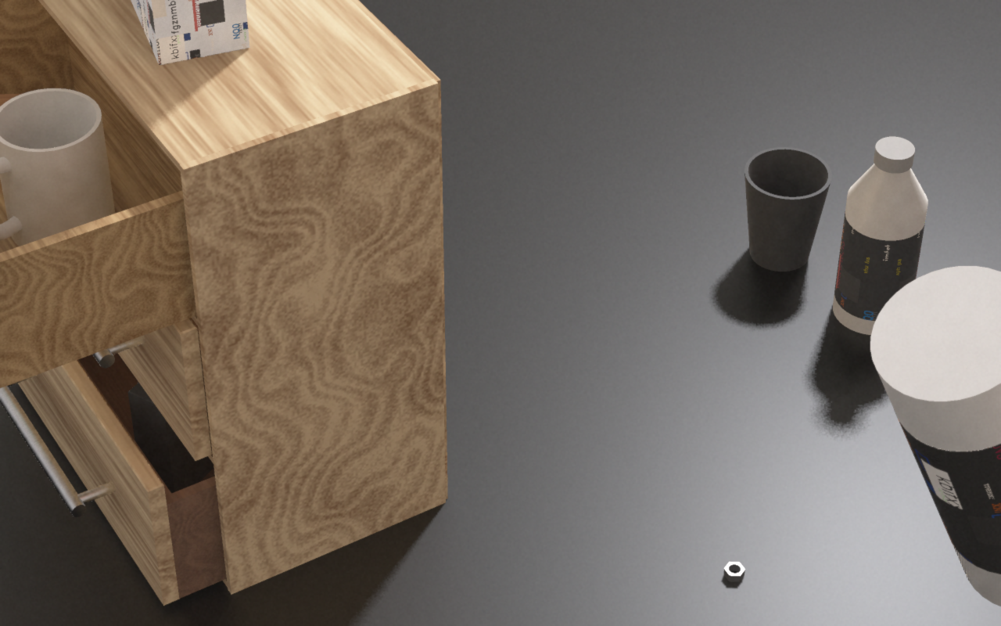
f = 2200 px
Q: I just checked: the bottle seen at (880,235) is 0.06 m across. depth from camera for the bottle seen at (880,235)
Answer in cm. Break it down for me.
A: True size: about 6.0 cm (given)
Opposite edges: (843, 229), (921, 241)
Size in pixels = sqrt((921 - 843)^2 + (241 - 229)^2) = 79 px
Distance = focal length * true size / size in pixels = 2200 * 6.0 / 79 = 167.1 cm
